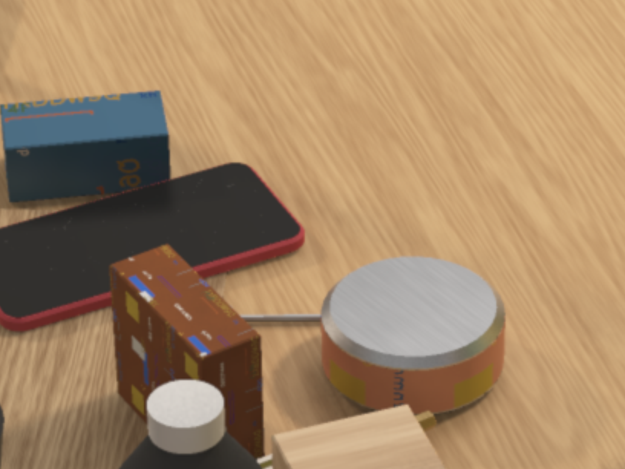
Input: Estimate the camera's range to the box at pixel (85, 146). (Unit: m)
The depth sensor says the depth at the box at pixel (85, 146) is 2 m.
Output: 2m
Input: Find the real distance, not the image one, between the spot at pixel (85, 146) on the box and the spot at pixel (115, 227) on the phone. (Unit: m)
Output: 0.06m
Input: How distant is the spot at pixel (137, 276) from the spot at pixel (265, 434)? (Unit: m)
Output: 0.12m
